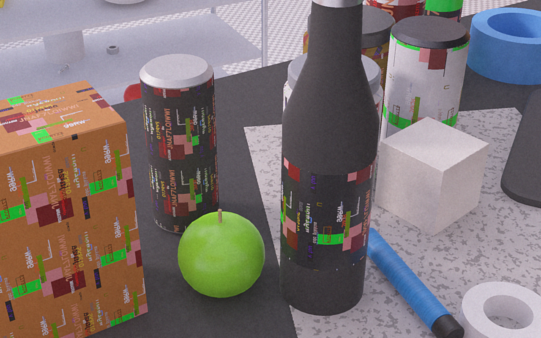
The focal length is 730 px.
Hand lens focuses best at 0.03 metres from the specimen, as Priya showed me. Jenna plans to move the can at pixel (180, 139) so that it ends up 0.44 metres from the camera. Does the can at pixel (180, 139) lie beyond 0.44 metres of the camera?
yes
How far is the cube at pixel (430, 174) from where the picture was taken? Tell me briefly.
That's 0.55 metres.
